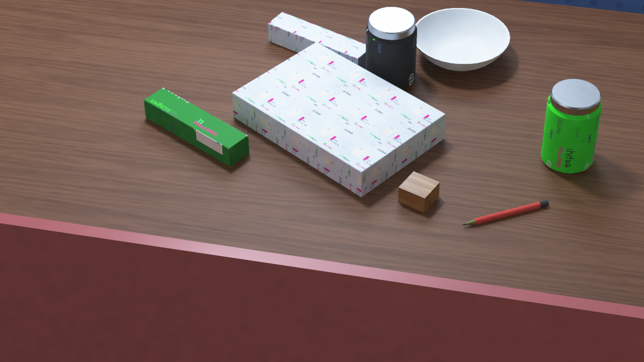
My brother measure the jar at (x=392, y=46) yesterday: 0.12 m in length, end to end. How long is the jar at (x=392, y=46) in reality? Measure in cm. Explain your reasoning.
True size = 12.0 cm (your figure)
Answer: 12.0 cm
